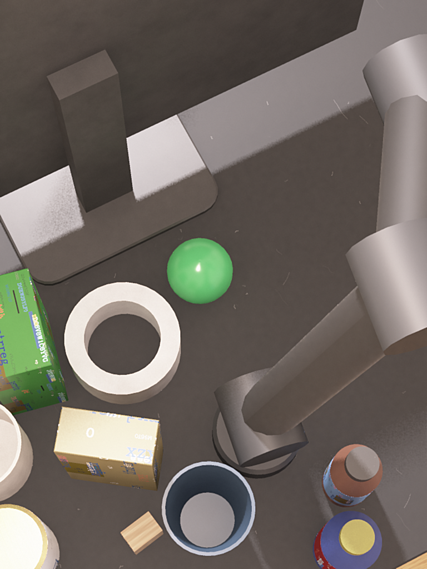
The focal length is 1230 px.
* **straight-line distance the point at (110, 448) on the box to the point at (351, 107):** 19.5 inches
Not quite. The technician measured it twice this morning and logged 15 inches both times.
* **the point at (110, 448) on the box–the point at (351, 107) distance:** 15 inches
